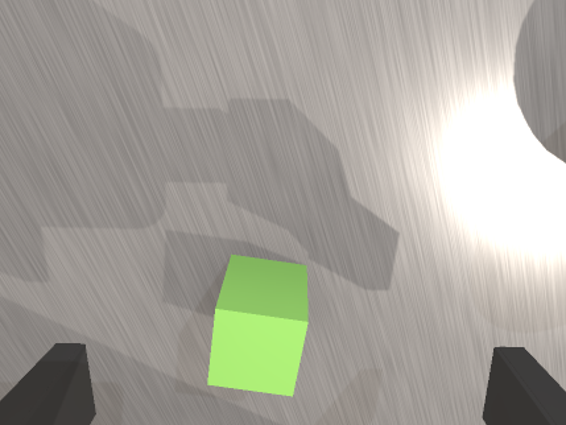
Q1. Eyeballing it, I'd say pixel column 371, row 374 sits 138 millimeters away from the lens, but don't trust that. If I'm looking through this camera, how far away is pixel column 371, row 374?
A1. Maybe 158 millimeters.

